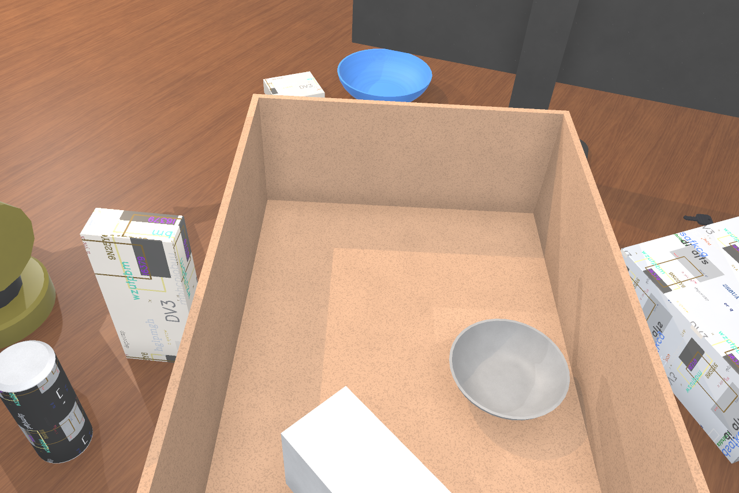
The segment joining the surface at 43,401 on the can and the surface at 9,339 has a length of 19.7 centimetres.
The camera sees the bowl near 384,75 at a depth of 116 centimetres.
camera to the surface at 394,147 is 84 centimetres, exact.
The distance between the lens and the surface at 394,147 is 84 centimetres.
